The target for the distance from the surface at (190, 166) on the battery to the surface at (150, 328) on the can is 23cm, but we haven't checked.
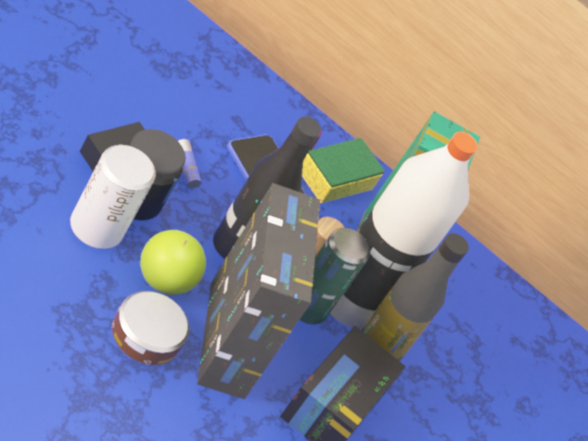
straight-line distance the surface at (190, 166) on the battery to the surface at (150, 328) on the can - 28cm
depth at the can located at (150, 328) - 228cm
